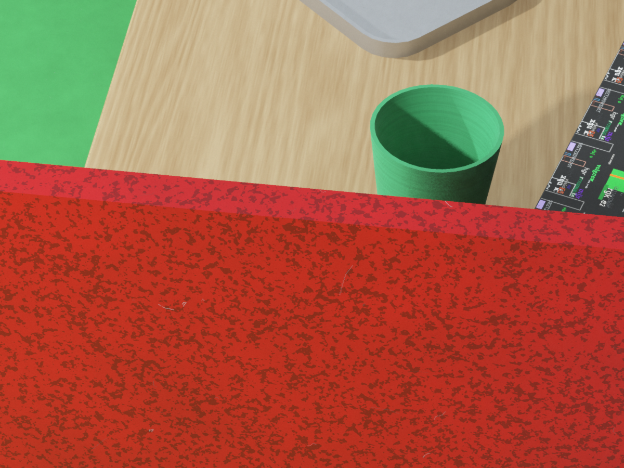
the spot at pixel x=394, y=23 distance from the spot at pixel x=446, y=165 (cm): 22.8
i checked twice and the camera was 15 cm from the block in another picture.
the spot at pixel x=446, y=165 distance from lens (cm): 128.6
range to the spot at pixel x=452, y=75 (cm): 143.7
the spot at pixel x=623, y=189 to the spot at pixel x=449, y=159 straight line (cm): 20.7
